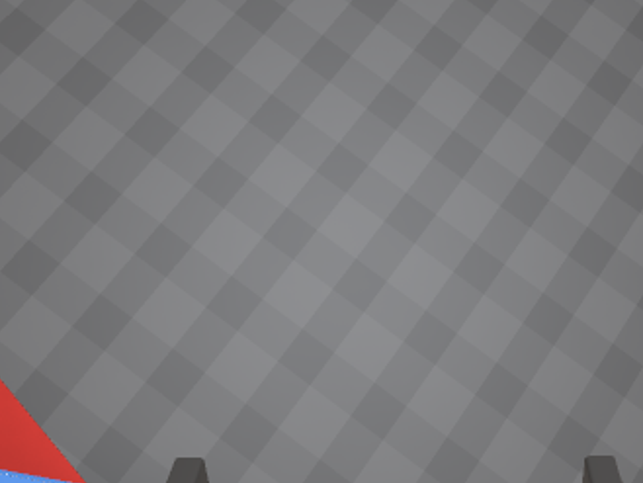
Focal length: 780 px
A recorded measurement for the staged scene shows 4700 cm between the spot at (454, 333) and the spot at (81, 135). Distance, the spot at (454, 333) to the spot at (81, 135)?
About 27.7 cm, going by the photo. Is 4700 cm a typo?

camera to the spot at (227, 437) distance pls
~49 cm

